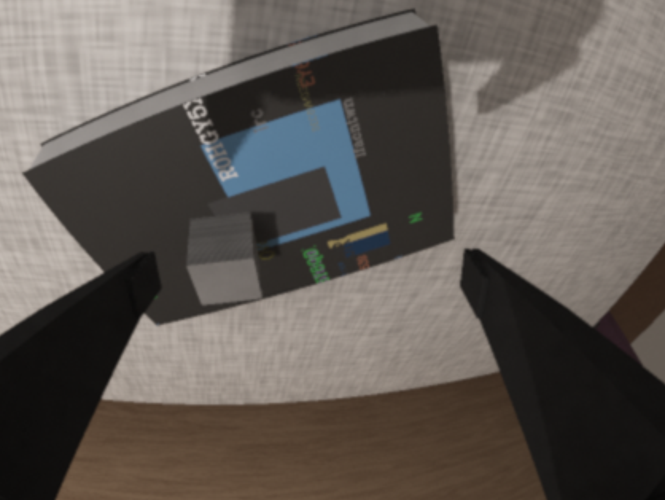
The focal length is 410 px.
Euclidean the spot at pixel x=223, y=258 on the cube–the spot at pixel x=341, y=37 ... 12 cm
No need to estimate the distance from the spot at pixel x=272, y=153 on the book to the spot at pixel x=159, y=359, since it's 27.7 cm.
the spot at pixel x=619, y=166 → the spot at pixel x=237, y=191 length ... 32.1 cm
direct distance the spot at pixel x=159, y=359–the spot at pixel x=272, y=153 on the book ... 27.7 cm
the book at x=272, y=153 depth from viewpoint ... 19.5 cm
